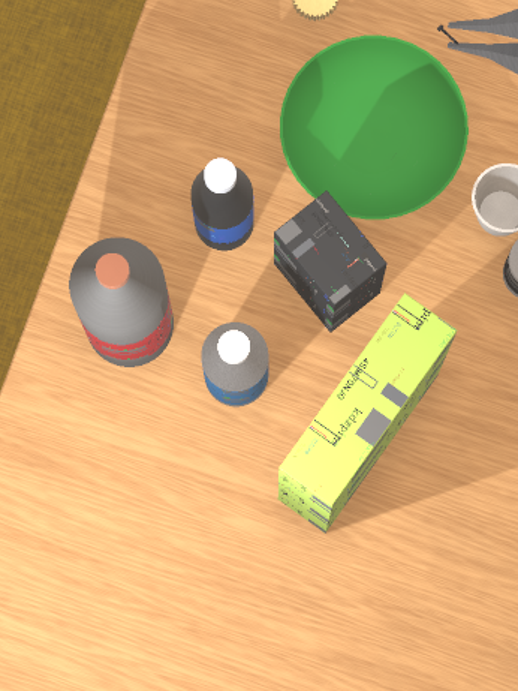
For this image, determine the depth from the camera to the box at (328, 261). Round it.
Approximately 259 centimeters.
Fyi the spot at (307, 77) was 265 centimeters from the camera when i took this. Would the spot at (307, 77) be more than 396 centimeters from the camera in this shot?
No.
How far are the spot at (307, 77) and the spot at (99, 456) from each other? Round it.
Straight line: 41 centimeters.
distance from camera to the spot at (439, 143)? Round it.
The depth is 266 centimeters.
